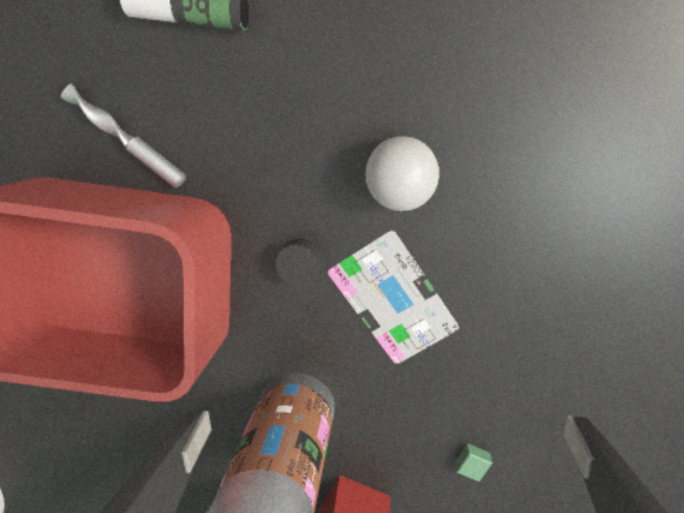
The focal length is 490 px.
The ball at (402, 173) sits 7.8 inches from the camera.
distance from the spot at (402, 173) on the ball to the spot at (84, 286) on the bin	6.9 inches
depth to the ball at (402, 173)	7.8 inches
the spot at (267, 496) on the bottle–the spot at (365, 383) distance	3.6 inches
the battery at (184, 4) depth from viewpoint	8.1 inches
